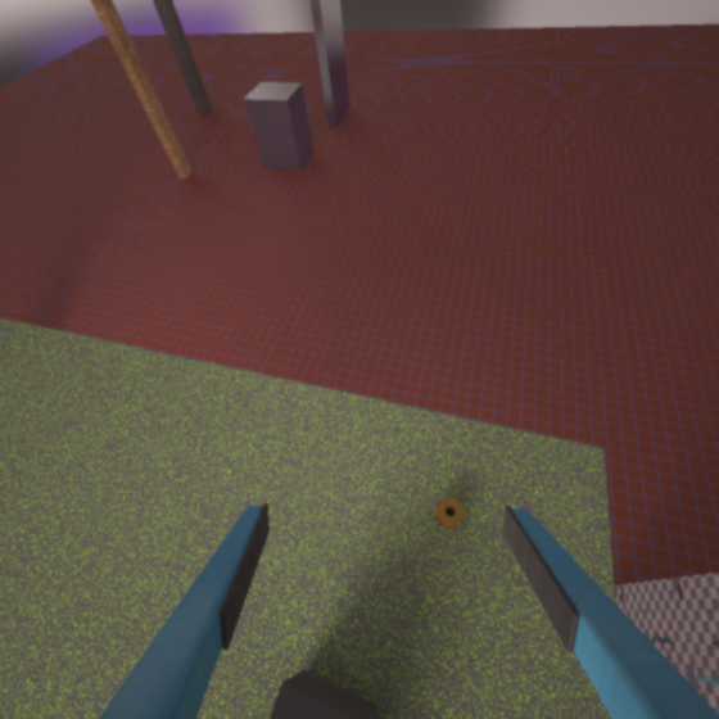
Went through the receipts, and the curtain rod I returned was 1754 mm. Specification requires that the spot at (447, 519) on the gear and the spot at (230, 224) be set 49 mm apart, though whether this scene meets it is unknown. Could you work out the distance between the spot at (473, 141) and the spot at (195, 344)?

1930 mm

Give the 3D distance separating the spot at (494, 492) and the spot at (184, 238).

1967 mm

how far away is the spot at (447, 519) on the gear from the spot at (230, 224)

1932 mm

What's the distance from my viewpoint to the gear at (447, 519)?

317 mm

